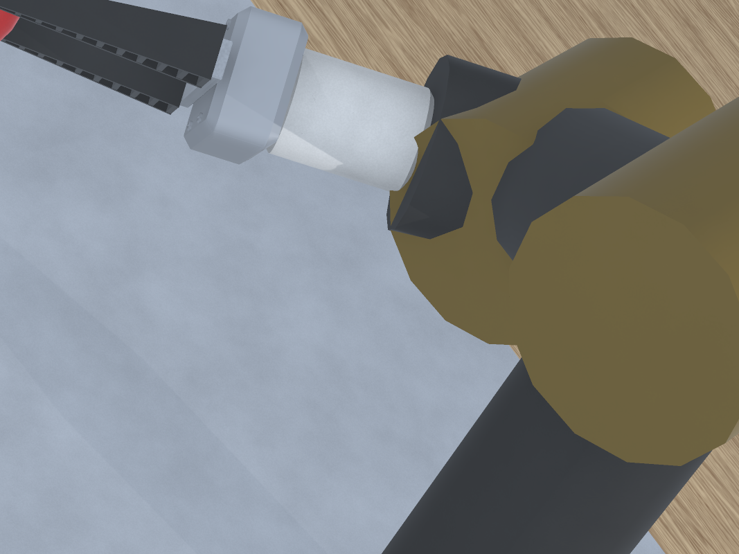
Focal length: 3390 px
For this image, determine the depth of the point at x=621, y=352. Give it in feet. 4.2ft
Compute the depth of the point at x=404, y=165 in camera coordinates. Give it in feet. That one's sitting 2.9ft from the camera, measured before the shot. 2.9ft
